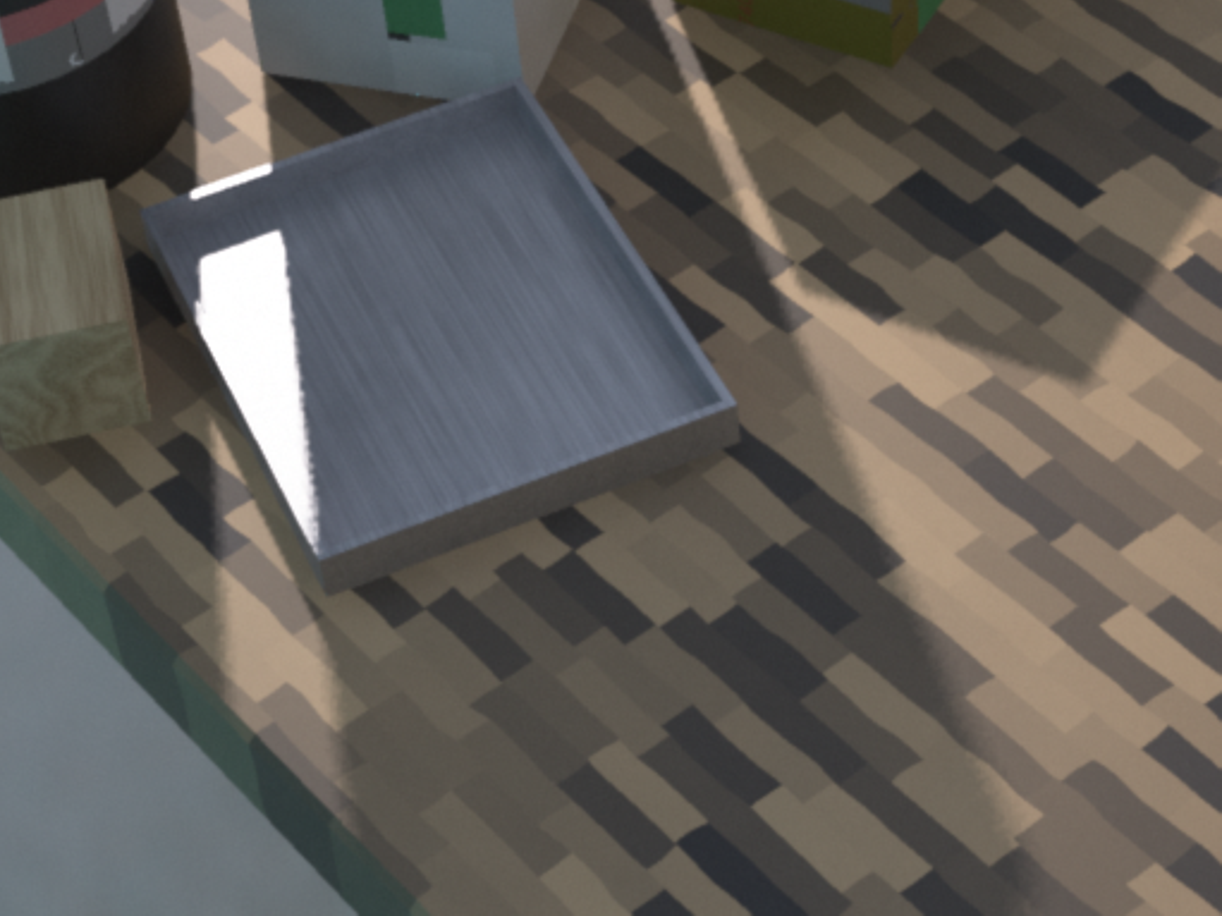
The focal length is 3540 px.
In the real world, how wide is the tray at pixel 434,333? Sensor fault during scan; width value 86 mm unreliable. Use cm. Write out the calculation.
Depth ≈ 80.1 cm
Endpoints: (231, 404), (634, 252)
Span in the image = √((634 - 231)² + (404 - 252)²) = 431 px
Real span = depth × span in the image / focal length = 80.1 × 431 / 3540 = 9.8 cm
